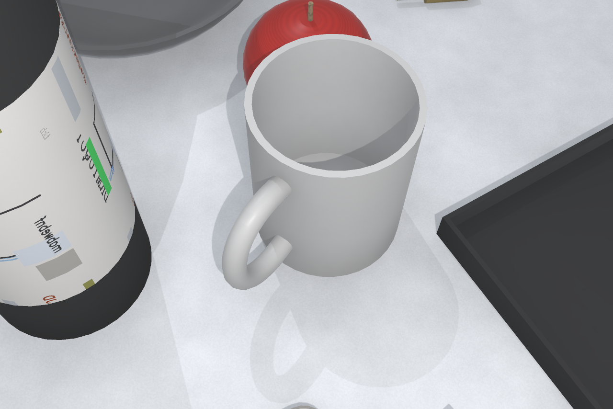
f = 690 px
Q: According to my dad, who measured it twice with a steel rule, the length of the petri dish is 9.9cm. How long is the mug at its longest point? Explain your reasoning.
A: Distance ≈ 30.5 cm
Edges: (312, 274), (345, 34)
Span in the image = √((345 - 312)² + (274 - 34)²) = 242 px
Physical span = distance × span in the image / focal length = 30.5 × 242 / 690 = 10.7 cm
